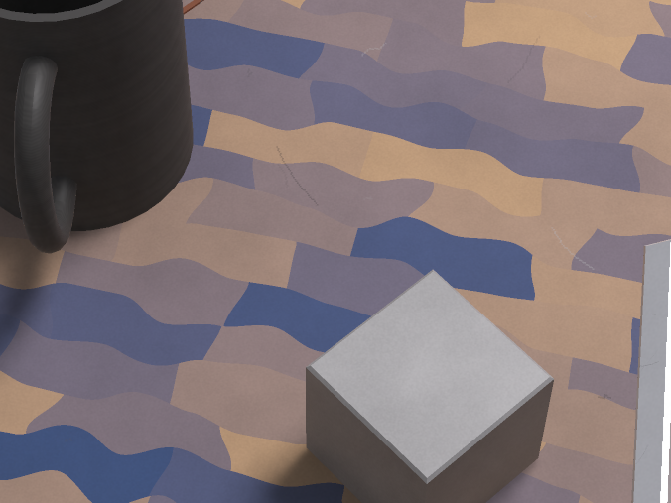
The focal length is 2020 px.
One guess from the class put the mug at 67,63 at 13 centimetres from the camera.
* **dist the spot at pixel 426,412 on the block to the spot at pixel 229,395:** 8.4 centimetres
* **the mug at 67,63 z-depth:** 58.8 centimetres
